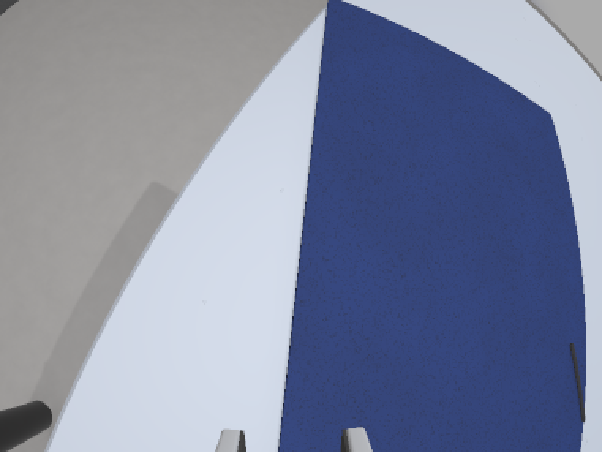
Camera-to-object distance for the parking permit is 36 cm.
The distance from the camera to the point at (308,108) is 22 cm.
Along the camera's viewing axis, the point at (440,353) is 19 cm out.
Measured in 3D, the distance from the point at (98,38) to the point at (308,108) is 150 cm.
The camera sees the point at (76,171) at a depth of 107 cm.
